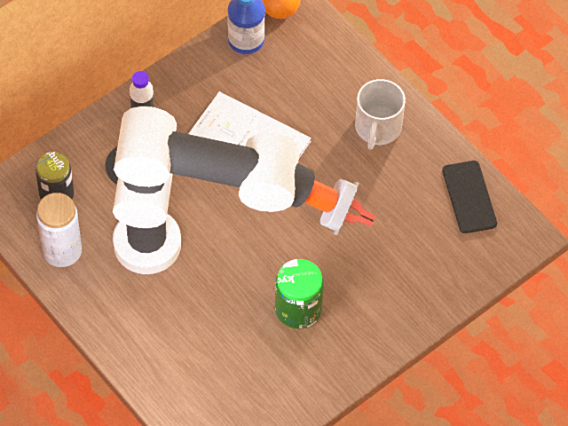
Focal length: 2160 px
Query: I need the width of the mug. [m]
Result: 0.09
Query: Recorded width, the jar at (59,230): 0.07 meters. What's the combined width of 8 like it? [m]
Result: 0.56
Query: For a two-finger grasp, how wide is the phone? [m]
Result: 0.07
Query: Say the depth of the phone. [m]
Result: 4.08
